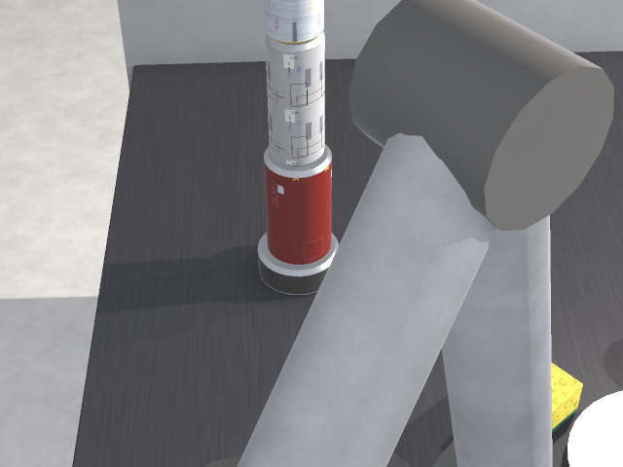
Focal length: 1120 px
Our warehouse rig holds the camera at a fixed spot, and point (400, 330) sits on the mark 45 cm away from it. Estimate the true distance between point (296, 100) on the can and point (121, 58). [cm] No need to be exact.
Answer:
171 cm
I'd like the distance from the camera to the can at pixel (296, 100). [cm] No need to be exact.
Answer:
89 cm
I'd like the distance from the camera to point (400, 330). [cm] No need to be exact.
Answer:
45 cm
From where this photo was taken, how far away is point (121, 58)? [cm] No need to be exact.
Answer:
252 cm
